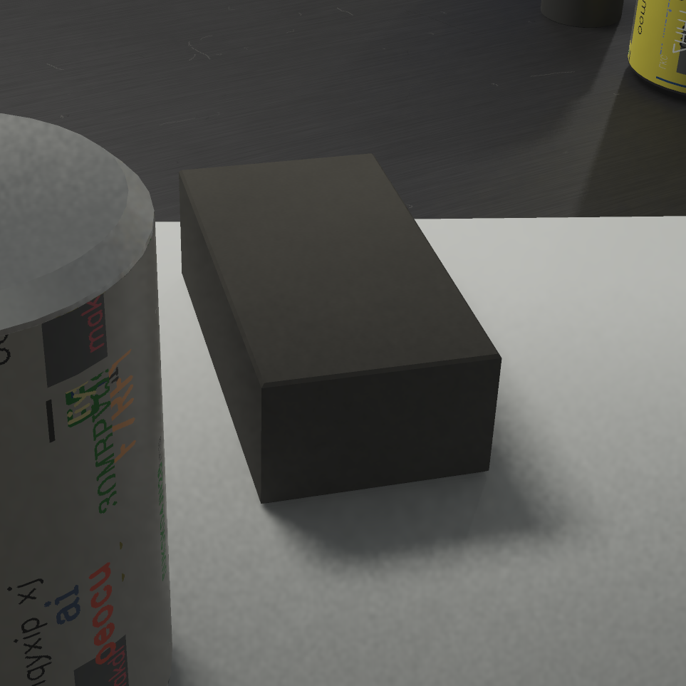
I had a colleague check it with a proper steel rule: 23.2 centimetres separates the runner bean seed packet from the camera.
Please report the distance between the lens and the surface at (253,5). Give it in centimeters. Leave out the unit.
65.1
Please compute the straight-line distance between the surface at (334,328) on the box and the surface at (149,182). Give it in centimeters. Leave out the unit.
18.1
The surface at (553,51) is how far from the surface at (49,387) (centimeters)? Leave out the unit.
43.8
